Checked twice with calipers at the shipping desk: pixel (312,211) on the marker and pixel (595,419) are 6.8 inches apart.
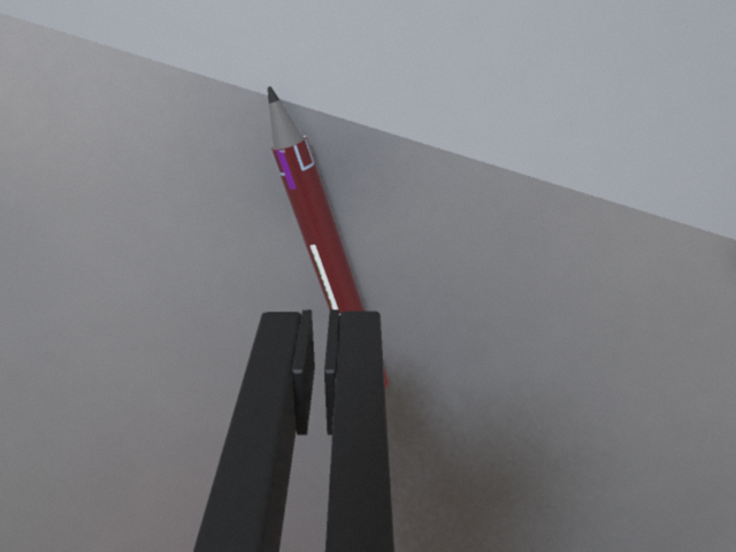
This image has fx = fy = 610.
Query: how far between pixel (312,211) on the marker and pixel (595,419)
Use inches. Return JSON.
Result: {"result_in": 6.8}
